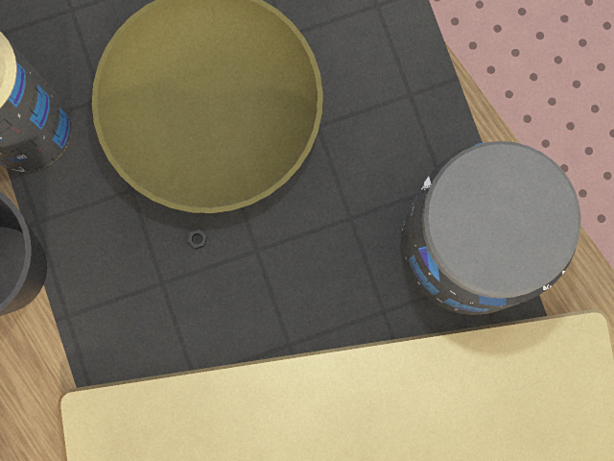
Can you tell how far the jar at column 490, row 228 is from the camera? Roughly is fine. 0.55 m
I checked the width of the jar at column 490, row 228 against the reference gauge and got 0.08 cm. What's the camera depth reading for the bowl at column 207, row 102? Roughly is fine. 0.67 m
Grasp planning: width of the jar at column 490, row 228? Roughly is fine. About 0.08 m, going by the photo. Is 0.08 cm a typo?
